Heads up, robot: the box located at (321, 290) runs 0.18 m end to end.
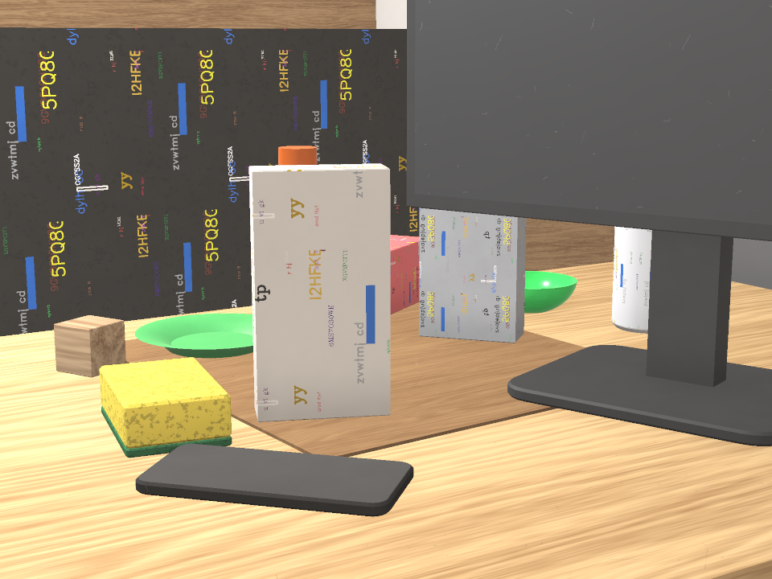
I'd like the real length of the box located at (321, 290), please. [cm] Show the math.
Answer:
Actual size ≈ 18.0 cm (from the question)
So the length is 18.0 cm.
